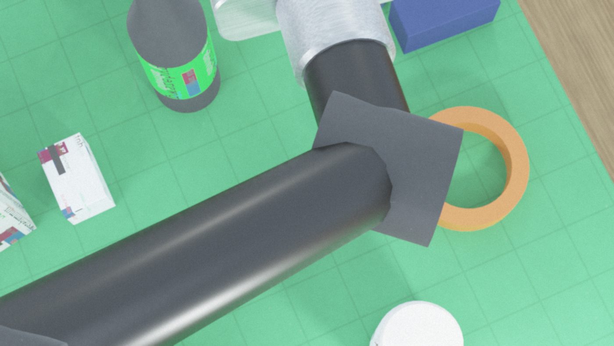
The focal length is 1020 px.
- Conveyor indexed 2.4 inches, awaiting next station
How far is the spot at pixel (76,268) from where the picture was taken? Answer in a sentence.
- The spot at pixel (76,268) sits 16.5 inches from the camera.
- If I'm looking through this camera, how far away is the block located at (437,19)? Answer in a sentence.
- Seen from the camera, the block located at (437,19) lies at a depth of 34.5 inches.
